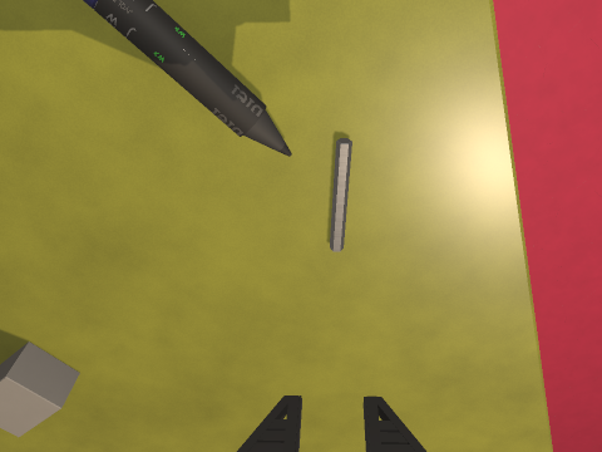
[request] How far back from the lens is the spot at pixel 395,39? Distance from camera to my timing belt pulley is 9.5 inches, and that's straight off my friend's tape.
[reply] 7.9 inches
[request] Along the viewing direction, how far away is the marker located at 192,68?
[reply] 7.7 inches
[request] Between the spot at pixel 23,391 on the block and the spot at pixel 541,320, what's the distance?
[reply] 59.8 inches
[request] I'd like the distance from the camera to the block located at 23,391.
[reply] 11.5 inches
